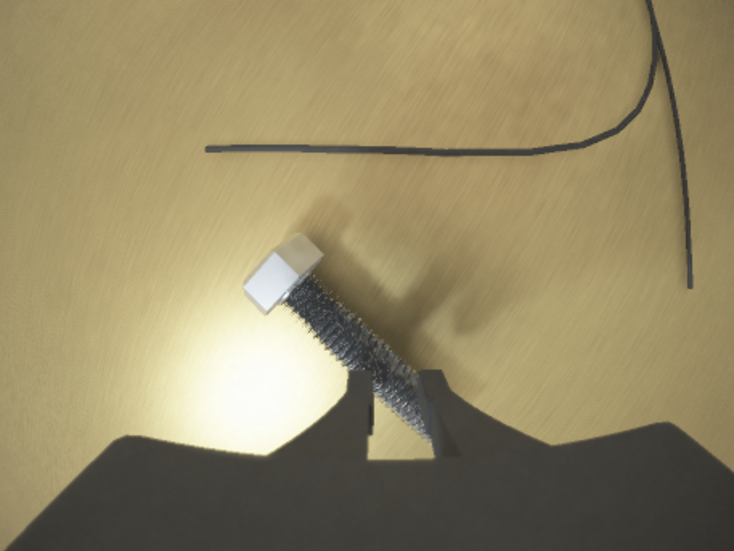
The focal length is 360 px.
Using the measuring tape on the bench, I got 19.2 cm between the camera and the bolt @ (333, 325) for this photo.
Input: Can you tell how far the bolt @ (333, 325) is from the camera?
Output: 19.2 cm
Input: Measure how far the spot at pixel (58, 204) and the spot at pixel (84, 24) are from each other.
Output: ~16.9 cm
